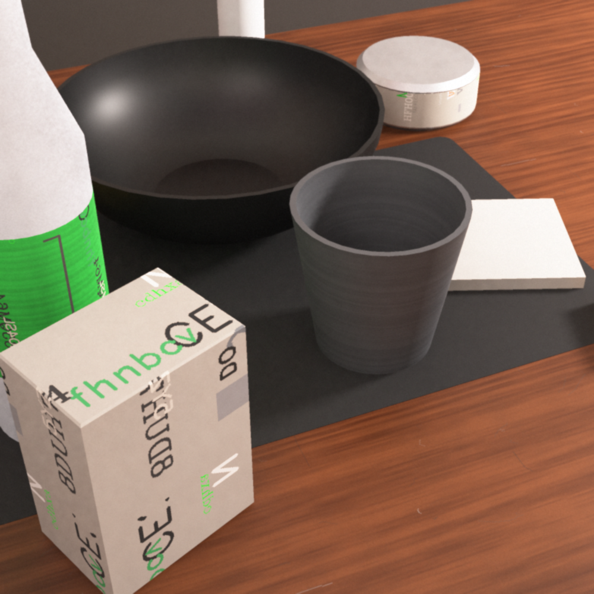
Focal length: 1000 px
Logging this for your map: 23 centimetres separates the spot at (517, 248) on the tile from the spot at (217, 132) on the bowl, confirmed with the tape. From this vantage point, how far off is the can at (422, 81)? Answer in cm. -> 70 centimeters
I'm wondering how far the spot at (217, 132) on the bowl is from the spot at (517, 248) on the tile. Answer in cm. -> 23 centimeters
